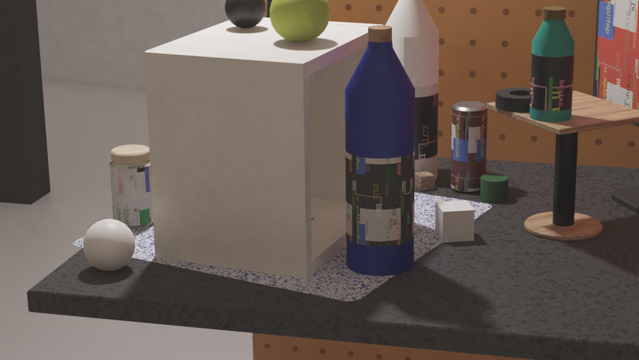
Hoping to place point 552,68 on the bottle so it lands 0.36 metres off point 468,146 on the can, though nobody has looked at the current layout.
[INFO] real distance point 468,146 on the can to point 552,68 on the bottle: 0.3 metres
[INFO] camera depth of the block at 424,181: 2 metres
